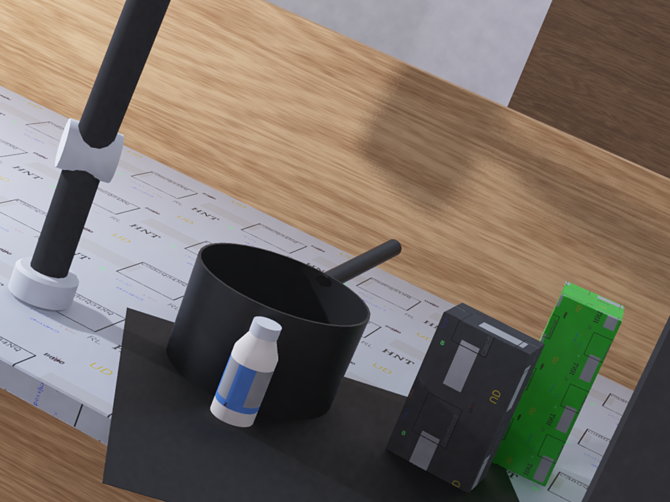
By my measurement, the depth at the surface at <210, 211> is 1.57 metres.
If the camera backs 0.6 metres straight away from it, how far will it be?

2.17 metres.

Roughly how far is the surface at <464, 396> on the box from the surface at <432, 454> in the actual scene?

0.05 metres.

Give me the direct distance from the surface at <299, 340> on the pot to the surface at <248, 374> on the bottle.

0.05 metres.

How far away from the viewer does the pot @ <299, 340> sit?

1.09 metres.

